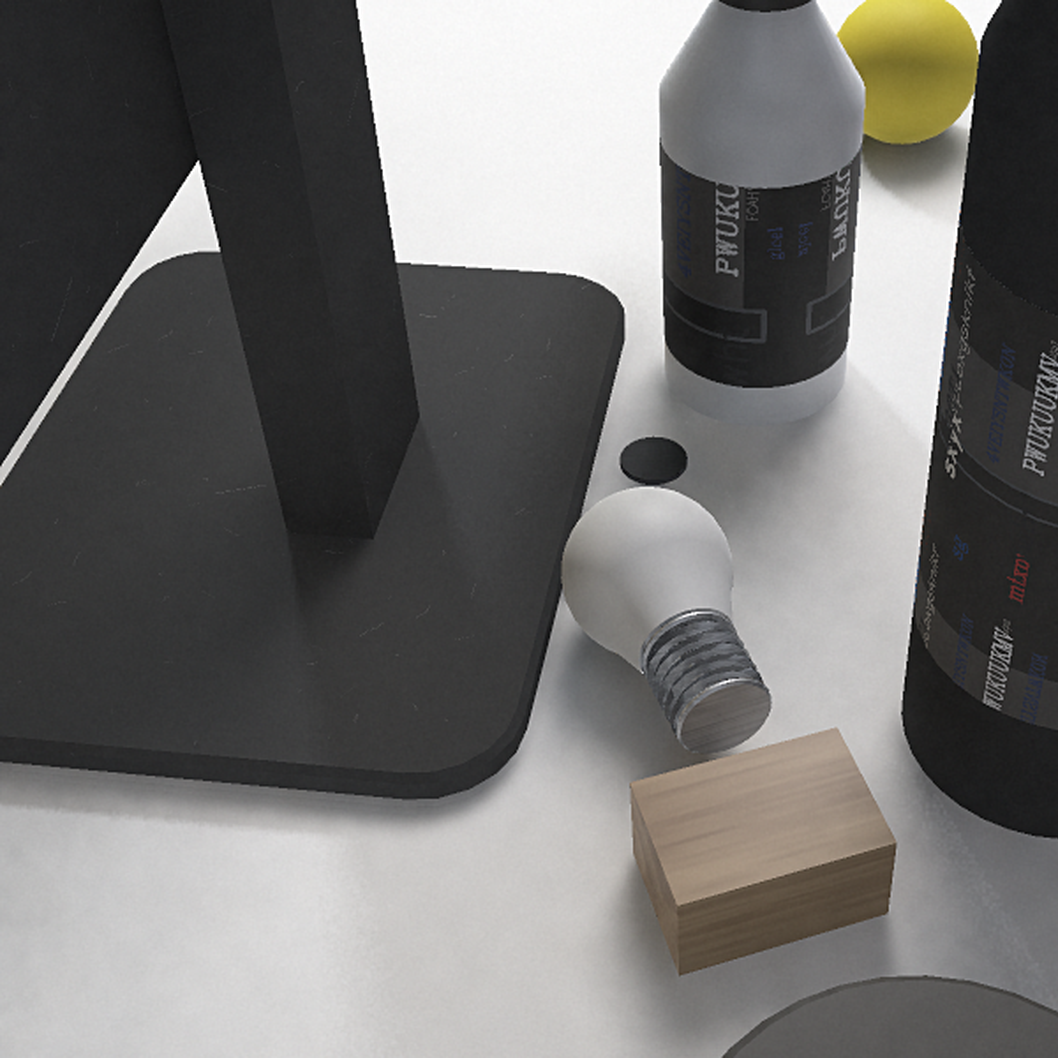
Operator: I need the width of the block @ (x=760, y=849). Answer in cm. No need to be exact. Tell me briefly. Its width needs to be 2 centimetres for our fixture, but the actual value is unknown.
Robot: The block @ (x=760, y=849): about 6 centimetres.
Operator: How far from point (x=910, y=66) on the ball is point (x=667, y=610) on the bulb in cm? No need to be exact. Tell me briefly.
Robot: That's roughly 28 centimetres.
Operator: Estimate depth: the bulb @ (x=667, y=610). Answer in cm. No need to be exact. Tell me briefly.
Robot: 41 centimetres or so.
